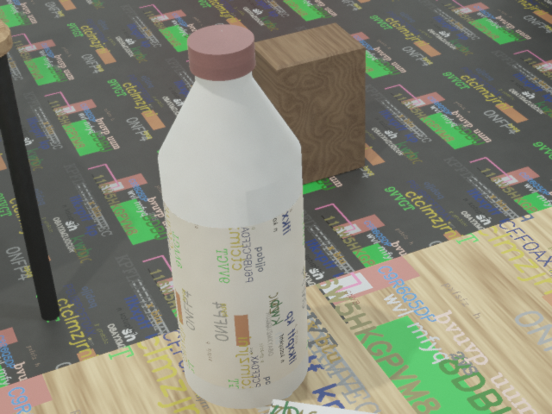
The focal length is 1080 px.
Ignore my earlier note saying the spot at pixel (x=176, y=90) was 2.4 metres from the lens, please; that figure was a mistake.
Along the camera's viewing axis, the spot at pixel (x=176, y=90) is 2.166 metres out.
